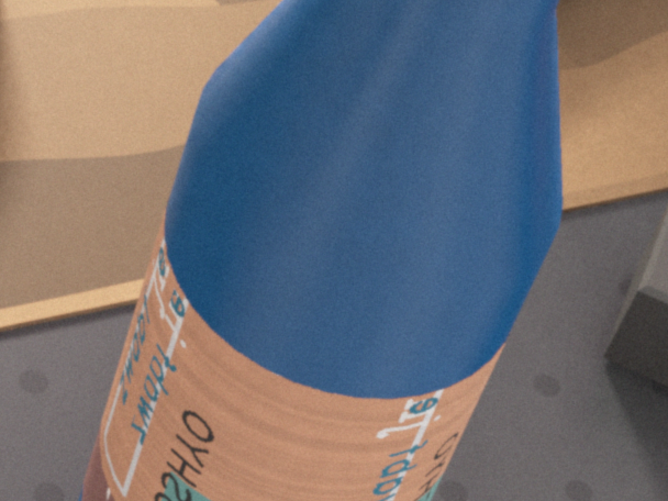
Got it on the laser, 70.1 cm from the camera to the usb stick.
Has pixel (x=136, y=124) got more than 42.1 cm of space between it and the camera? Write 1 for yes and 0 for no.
1
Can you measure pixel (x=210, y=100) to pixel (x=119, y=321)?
16.2 cm
